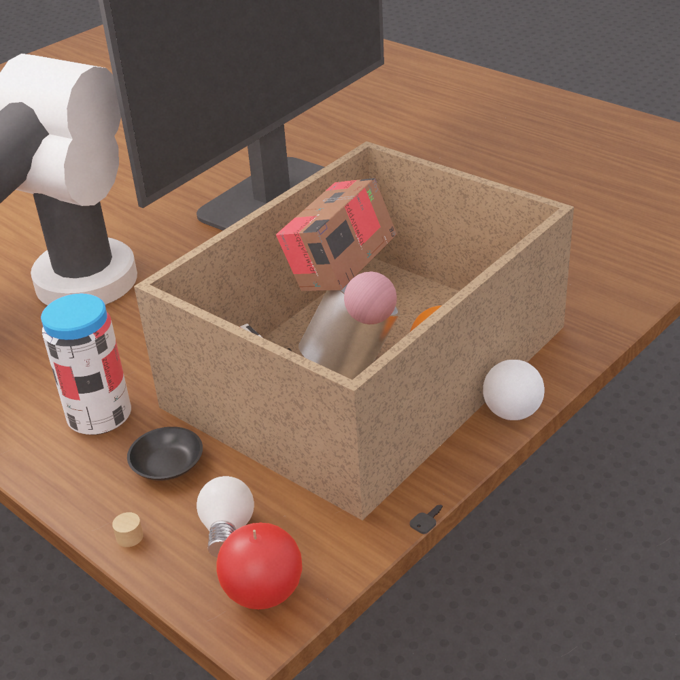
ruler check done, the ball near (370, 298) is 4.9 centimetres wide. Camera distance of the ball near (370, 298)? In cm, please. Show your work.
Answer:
Real size = 4.9 cm (given)
Opposite edges: (344, 297), (396, 297)
Size in pixels = 396 − 344 = 52 px
Focal length ≈ 1070 px
Depth = focal length × real size / size in pixels = 1070 × 4.9 / 52 = 100.8 cm
